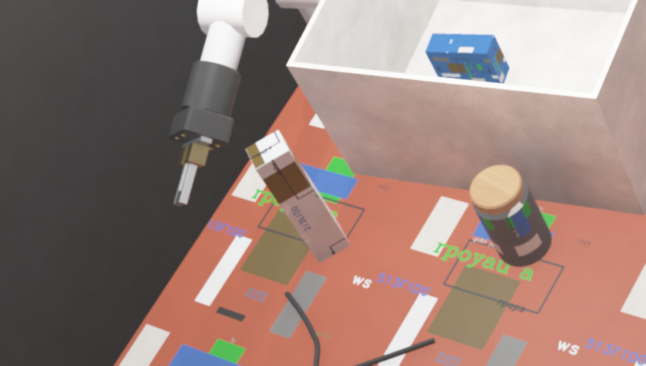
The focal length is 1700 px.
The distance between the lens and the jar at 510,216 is 6.3 feet.
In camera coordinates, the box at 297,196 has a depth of 6.7 feet.
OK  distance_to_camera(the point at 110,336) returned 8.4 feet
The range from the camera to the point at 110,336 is 8.4 feet.
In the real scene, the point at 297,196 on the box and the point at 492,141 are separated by 0.8 feet, point to point.
